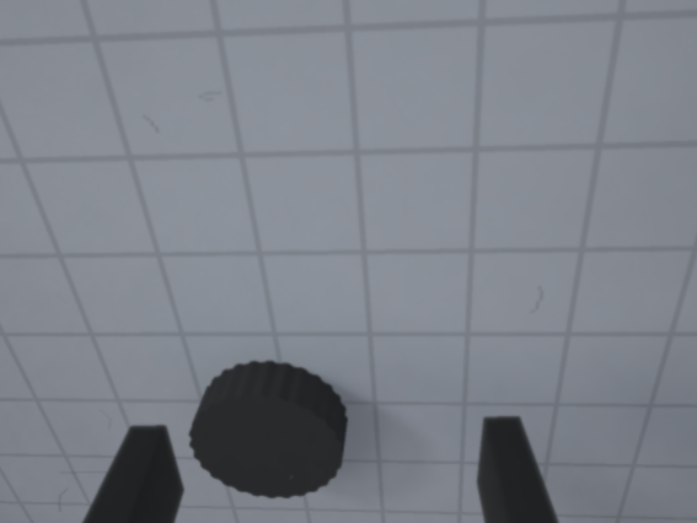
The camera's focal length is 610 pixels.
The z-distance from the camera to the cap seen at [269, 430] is 0.175 m.
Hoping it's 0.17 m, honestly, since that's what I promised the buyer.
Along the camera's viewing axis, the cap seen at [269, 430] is 0.175 m out.
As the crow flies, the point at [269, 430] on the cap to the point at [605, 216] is 0.108 m.
